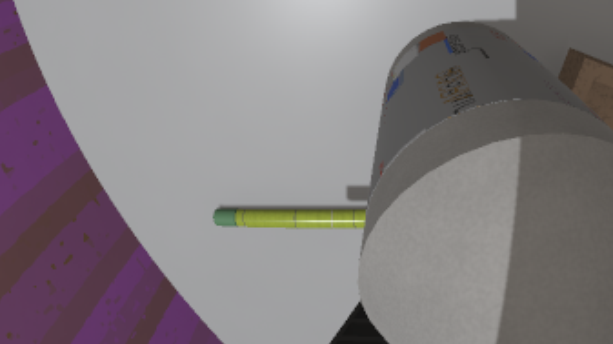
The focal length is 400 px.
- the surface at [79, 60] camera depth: 203 millimeters
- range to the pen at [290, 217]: 210 millimeters
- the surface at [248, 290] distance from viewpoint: 262 millimeters
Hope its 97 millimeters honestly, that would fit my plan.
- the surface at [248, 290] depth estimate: 262 millimeters
